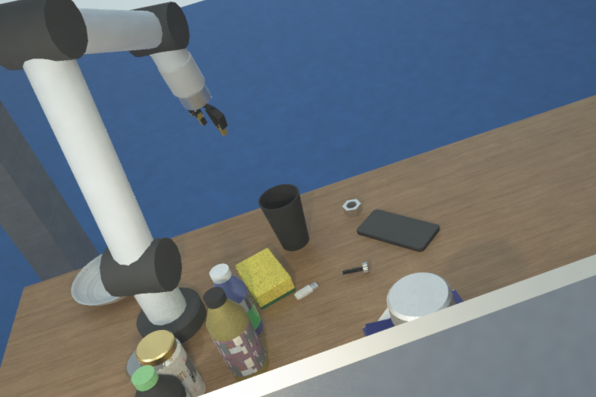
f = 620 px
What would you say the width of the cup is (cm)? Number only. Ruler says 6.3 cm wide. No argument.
6.3
